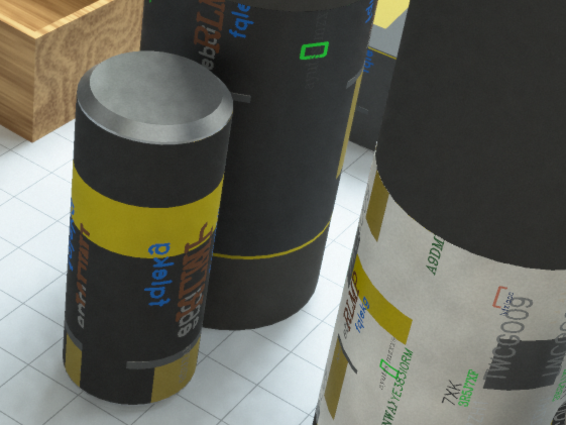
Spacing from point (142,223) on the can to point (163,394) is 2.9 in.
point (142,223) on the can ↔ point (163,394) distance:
2.9 in.
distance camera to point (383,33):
21.5 in.
